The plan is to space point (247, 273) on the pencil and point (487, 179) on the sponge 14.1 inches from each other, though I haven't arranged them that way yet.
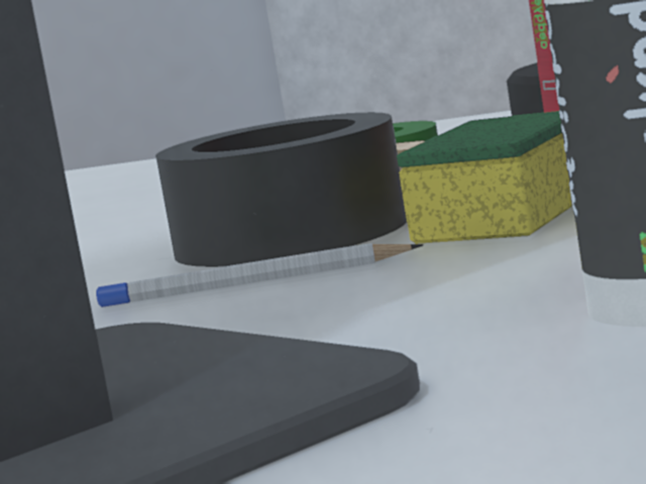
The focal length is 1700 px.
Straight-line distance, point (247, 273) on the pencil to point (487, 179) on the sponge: 4.1 inches.
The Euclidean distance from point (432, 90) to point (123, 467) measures 169.5 inches.
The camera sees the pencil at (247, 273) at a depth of 27.1 inches.
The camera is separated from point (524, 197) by 27.1 inches.
